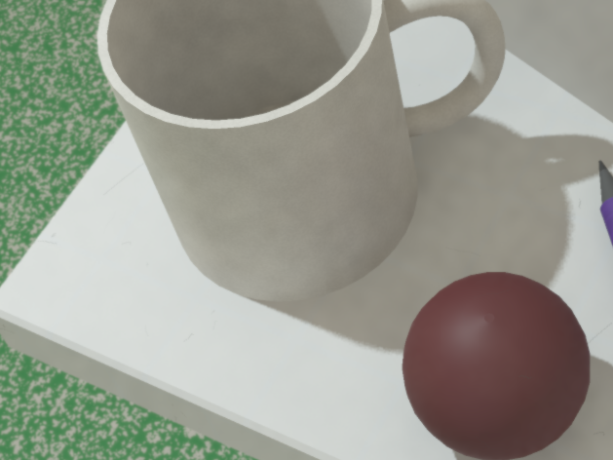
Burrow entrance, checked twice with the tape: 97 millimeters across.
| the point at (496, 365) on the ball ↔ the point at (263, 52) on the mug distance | 161 millimeters |
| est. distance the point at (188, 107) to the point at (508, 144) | 112 millimeters |
